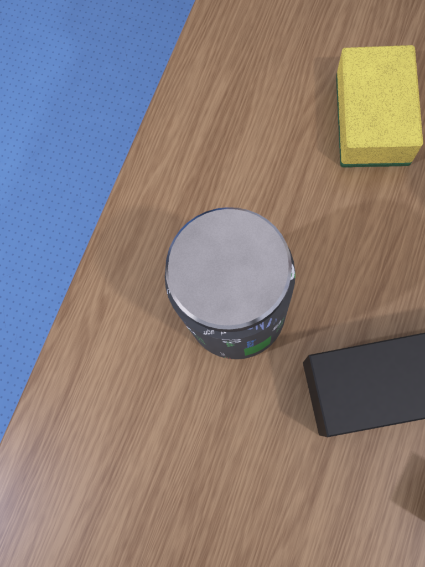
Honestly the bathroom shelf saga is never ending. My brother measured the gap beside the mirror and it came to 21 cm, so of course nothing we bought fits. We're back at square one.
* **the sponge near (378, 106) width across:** 7 cm
